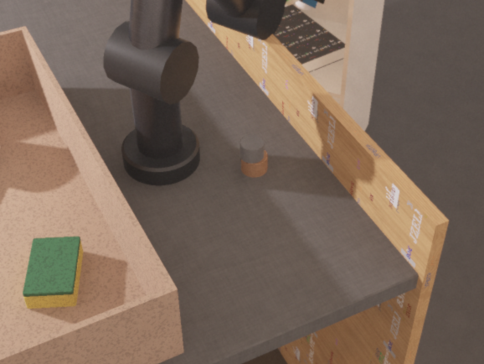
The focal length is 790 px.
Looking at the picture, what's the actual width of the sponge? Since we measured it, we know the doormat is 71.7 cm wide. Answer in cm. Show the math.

Depth: about 99.9 cm
Endpoints: (27, 269), (79, 275)
Span in the image = sqrt((79 - 27)^2 + (275 - 269)^2) = 52 px
Real span = depth * span in the image / focal length = 99.9 * 52 / 790 = 6.6 cm
